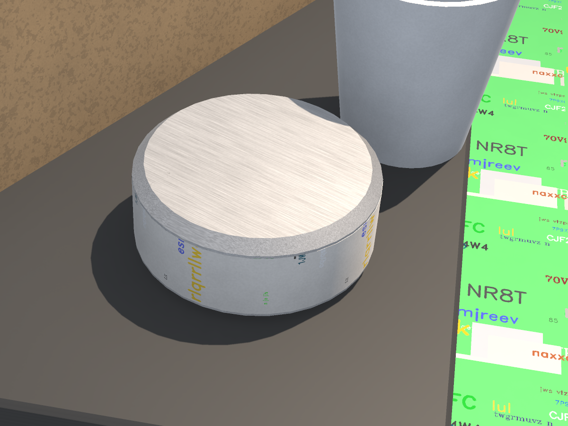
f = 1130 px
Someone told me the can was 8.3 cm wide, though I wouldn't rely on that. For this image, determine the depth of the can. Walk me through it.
Actual span ≈ 8.2 cm
Edges: (132, 201), (379, 207)
Apparent span = √((379 − 132)² + (207 − 201)²) = 247 px
Distance from the camera = focal length × actual span ÷ apparent span = 1130 × 8.2 ÷ 247 = 37.5 cm
